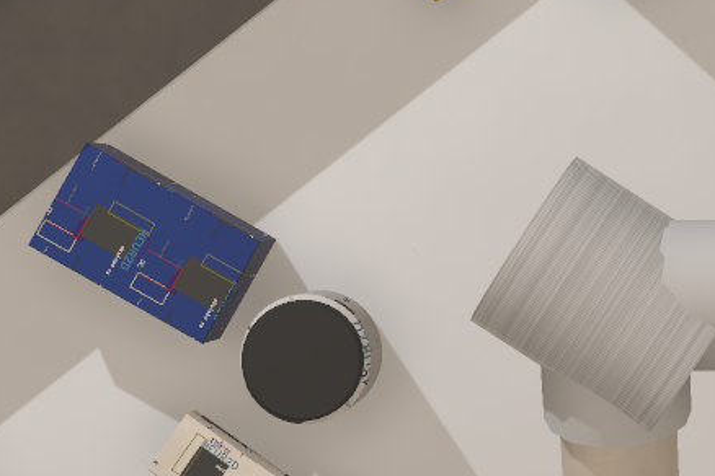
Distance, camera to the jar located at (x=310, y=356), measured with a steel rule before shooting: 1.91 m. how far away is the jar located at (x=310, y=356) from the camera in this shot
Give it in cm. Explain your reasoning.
Distance from the camera ~ 191.0 cm (given)
There's nothing to calculate: the depth is 191.0 cm.
